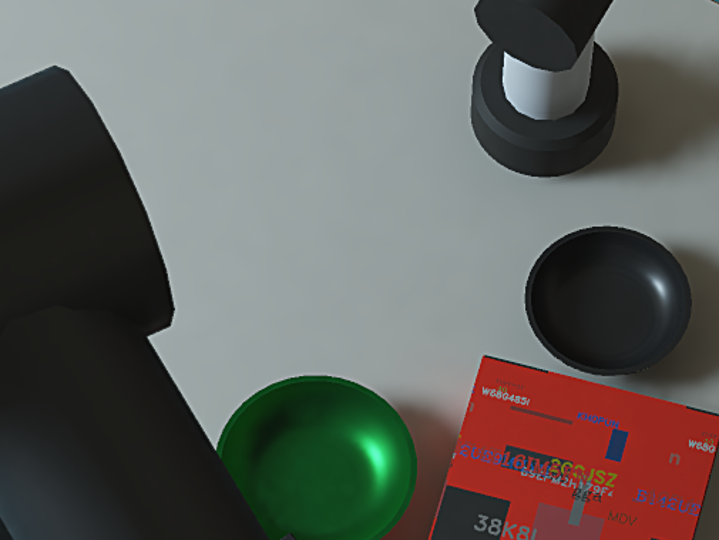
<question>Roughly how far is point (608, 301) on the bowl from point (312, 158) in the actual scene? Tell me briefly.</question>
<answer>About 0.17 meters.</answer>
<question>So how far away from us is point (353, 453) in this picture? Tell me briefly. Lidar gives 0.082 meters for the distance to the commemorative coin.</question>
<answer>About 2.13 meters from the camera.</answer>
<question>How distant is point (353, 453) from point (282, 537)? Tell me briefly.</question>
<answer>Estimated: 0.06 meters.</answer>
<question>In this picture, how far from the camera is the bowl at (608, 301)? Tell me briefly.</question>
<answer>Looks like 2.17 meters.</answer>
